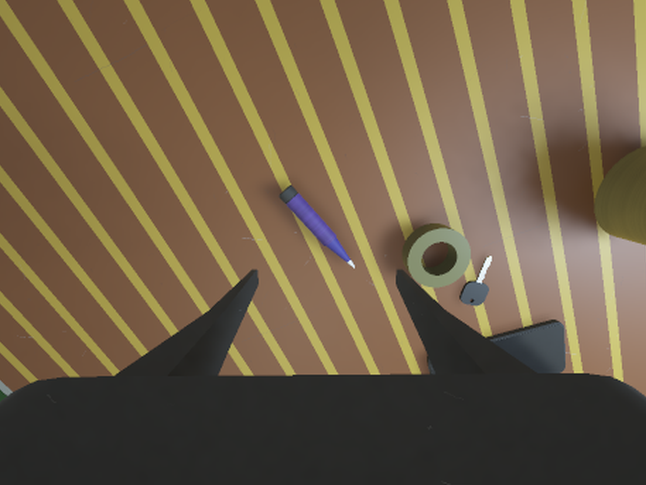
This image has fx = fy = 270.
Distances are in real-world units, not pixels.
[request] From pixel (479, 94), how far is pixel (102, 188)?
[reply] 0.325 meters.
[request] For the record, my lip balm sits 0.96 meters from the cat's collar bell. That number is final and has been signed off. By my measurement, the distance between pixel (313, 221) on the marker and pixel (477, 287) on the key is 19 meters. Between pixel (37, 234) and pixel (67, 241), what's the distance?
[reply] 0.025 meters.
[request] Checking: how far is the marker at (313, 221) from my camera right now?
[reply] 0.234 meters.
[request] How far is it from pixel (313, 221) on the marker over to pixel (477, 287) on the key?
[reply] That 19 meters doesn't fit this picture. I'd estimate 0.176 meters.
